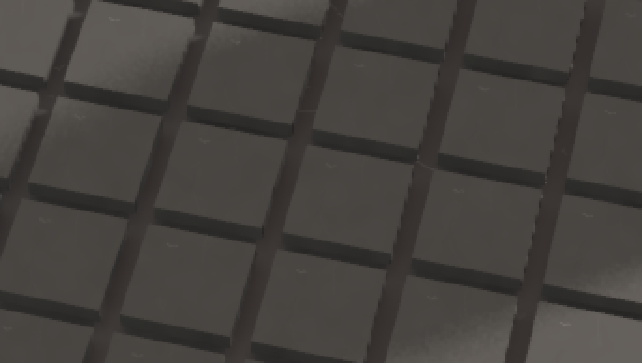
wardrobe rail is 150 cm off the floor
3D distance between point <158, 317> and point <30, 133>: 4 cm
